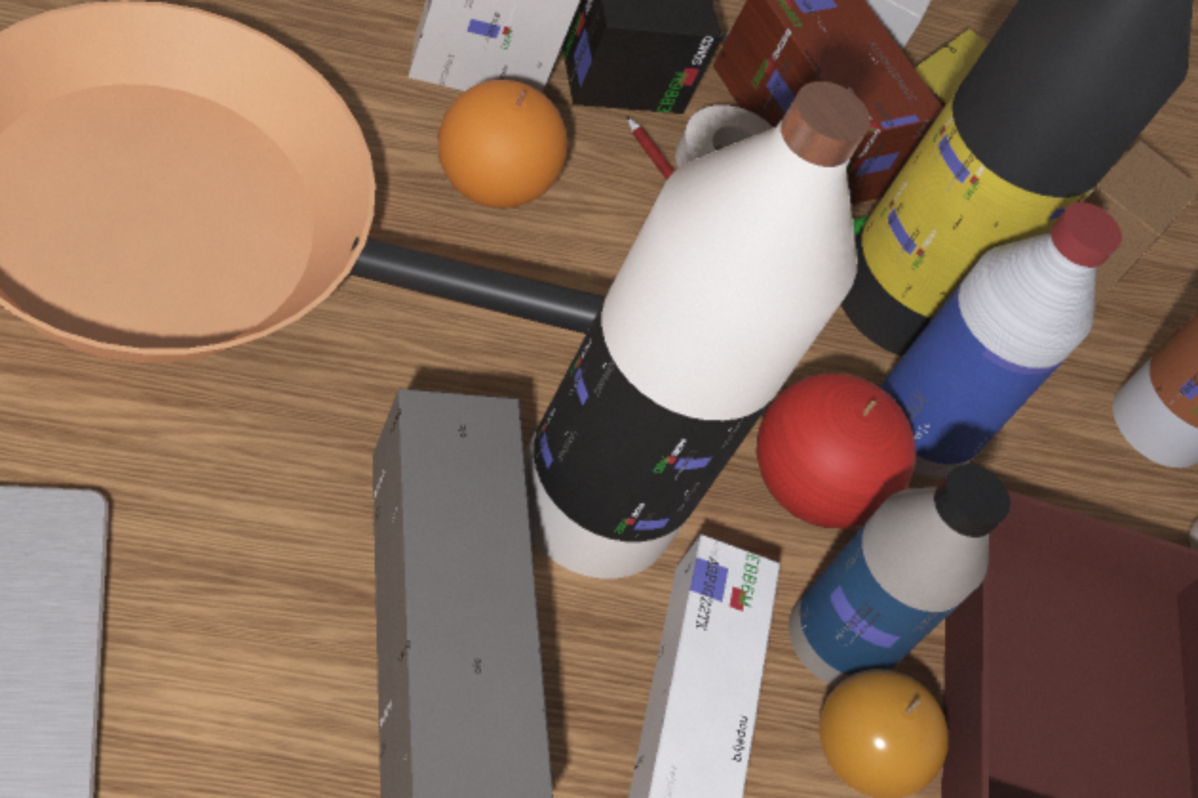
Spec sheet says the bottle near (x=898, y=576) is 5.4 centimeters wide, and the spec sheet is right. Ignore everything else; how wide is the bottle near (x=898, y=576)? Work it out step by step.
True size = 5.4 cm (given)
No estimate is needed, so the answer is 5.4 cm.
